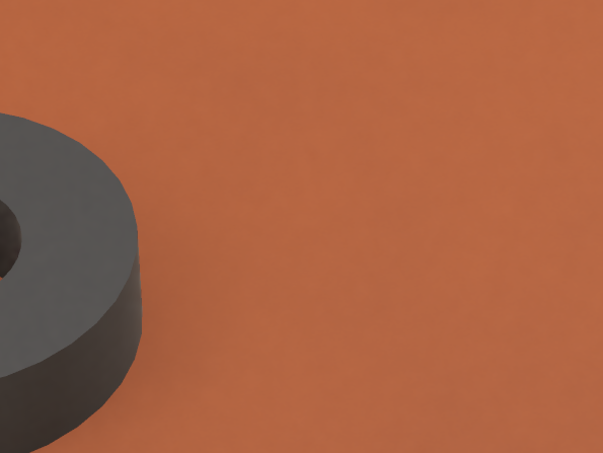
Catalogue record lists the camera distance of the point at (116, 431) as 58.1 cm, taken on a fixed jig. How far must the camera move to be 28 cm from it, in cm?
30.1 cm.
